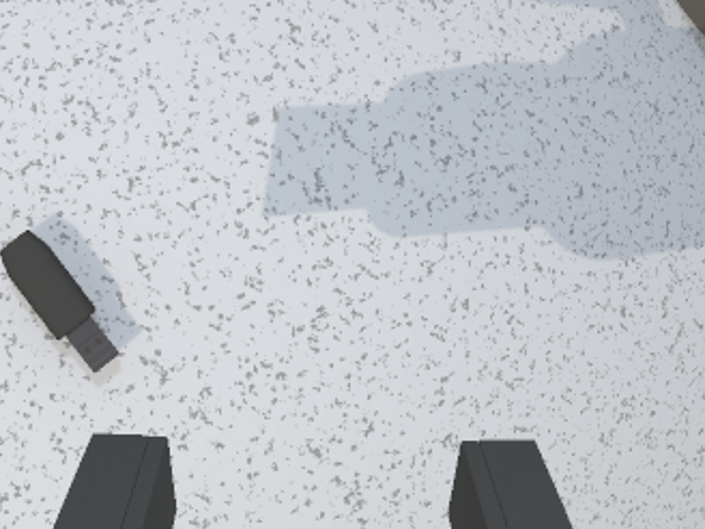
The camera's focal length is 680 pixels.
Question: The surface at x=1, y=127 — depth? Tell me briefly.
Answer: Looks like 6.3 inches.

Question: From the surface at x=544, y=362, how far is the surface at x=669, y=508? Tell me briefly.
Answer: Somewhere around 3.6 inches.

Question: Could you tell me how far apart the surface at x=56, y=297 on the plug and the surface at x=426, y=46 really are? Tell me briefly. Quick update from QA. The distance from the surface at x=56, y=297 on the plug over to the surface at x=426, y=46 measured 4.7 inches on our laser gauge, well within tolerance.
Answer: I get 4.7 inches.

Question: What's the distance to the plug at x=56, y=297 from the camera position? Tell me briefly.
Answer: 5.5 inches.

